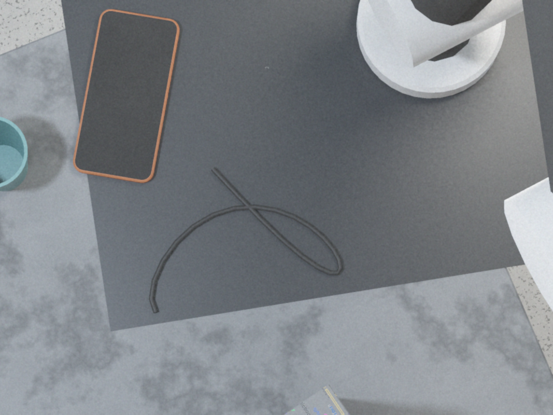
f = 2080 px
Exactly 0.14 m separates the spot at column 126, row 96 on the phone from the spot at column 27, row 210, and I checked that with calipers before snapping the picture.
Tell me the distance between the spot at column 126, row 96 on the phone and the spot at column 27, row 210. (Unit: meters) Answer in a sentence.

It comes to 0.14 m.

